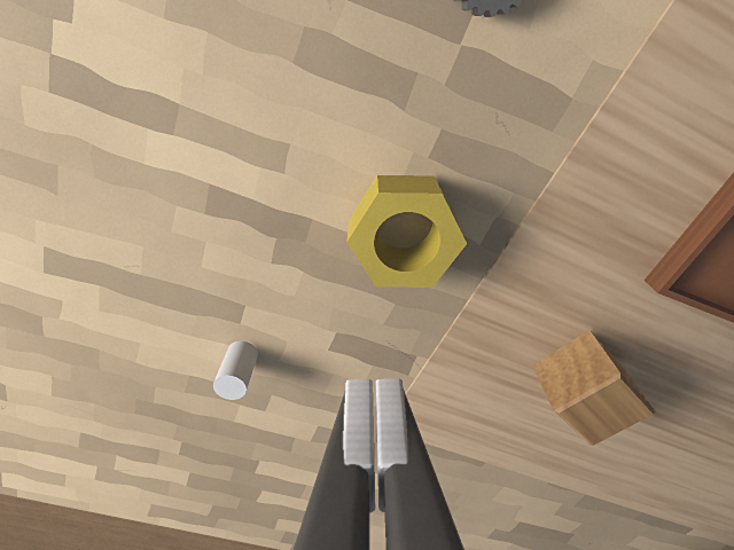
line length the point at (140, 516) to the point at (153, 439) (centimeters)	7.7
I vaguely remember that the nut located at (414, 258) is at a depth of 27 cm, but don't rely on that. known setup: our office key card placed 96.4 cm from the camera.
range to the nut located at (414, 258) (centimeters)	17.8
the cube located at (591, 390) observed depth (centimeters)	18.5
